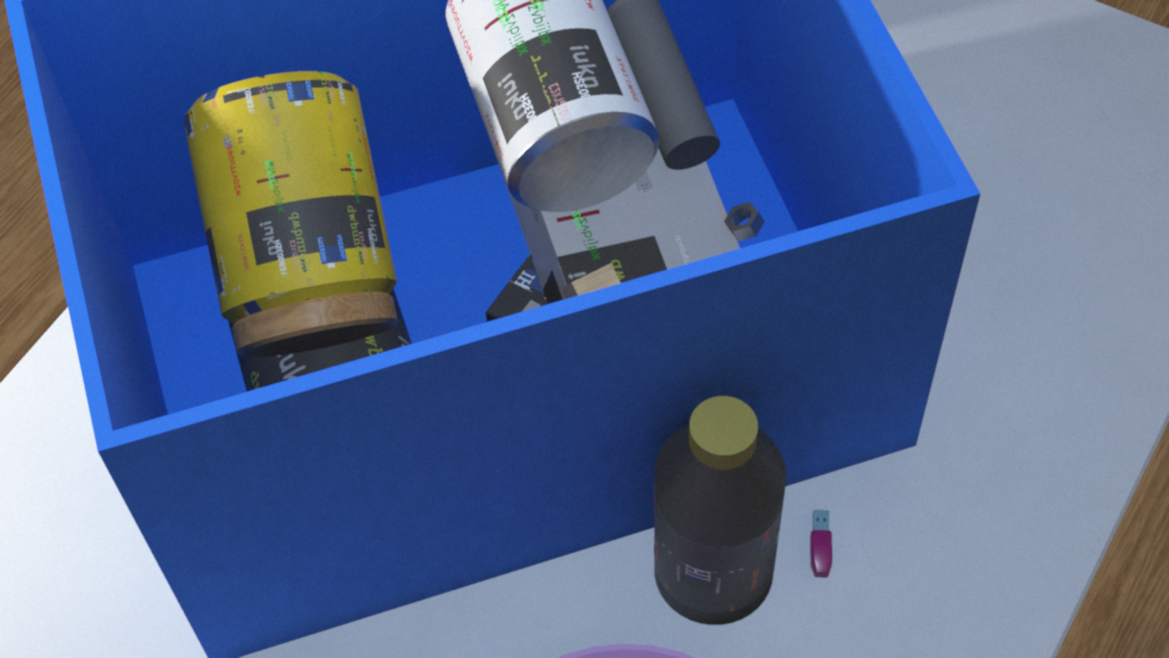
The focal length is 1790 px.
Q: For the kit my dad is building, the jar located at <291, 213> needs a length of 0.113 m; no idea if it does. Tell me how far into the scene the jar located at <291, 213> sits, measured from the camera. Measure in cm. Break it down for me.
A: Physical size ~ 13.1 cm
Endpoints: (264, 76), (319, 348)
Apparent size = sqrt((319 - 264)**2 + (348 - 76)**2) = 278 px
Distance = focal length * physical size / apparent size = 1790 * 13.1 / 278 = 84.3 cm
